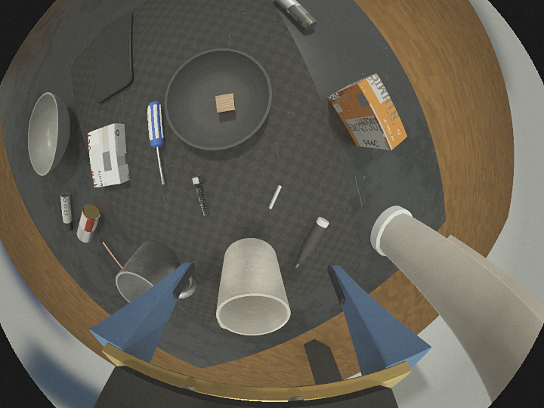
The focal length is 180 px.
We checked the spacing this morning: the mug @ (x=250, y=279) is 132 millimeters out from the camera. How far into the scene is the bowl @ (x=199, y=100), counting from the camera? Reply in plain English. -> The depth of the bowl @ (x=199, y=100) is 138 millimeters.
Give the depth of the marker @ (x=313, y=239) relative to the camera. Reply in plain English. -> The distance from the camera to the marker @ (x=313, y=239) is 188 millimeters.
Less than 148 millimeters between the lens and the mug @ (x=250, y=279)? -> Yes.
